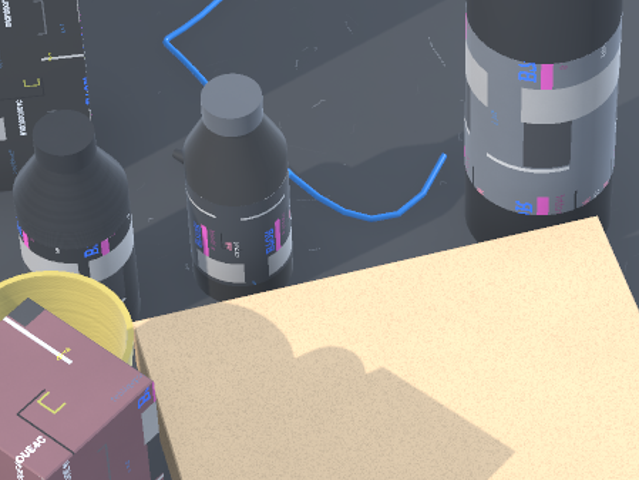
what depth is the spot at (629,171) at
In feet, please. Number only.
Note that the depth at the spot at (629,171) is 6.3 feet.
6.3
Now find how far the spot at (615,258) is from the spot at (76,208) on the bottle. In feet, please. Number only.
0.9
